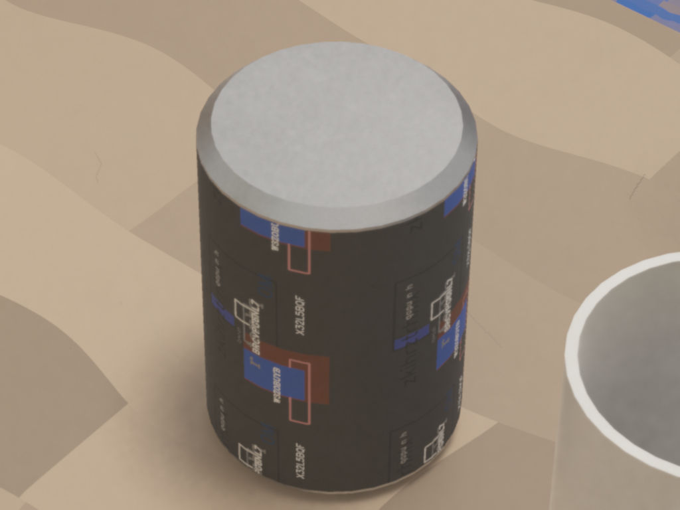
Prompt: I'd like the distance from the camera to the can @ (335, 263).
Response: ~25.7 in

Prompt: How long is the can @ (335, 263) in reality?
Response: ~5 in

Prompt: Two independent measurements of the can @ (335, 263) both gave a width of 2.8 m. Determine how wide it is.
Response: 2.8 m can't be right. It looks like about 2.8 in.

